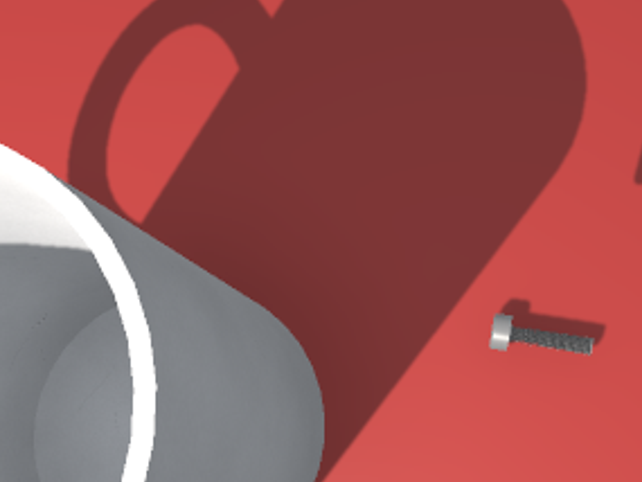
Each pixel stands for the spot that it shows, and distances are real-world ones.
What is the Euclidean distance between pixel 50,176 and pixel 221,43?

About 14 cm.

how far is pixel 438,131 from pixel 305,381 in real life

That's roughly 8.1 cm.

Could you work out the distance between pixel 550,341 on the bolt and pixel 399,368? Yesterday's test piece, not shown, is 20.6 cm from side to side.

Roughly 4.2 cm in a straight line.

